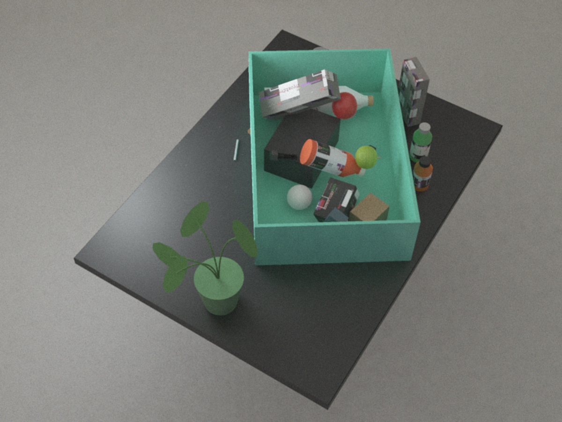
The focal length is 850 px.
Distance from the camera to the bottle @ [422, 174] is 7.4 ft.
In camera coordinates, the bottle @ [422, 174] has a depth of 7.4 ft.
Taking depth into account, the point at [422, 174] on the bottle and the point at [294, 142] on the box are 1.1 ft apart.
